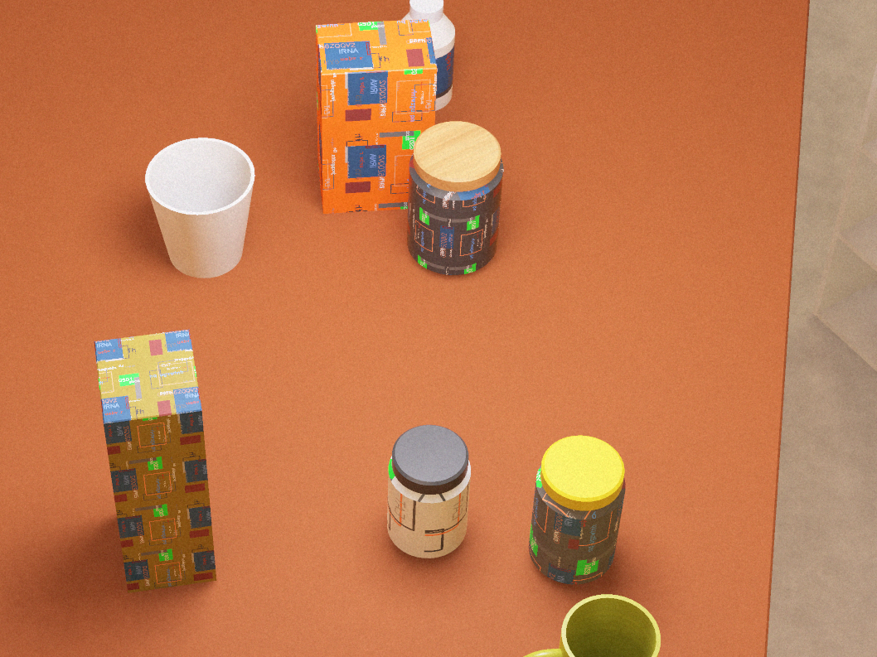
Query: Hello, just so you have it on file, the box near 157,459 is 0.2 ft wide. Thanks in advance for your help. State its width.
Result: 0.2 ft
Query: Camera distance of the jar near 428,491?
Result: approximately 4.4 ft
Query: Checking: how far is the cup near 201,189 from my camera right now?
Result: approximately 5.3 ft
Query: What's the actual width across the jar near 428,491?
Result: approximately 0.2 ft
